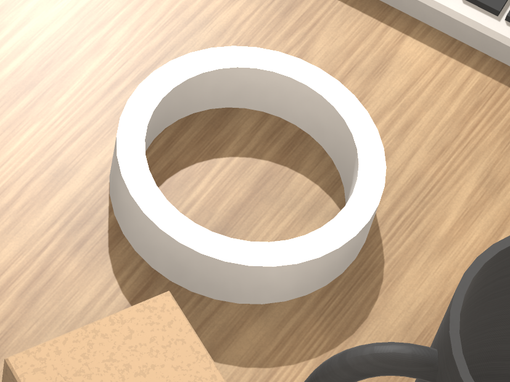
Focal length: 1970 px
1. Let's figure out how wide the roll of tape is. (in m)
0.094
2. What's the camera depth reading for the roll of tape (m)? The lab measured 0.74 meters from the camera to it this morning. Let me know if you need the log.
0.74
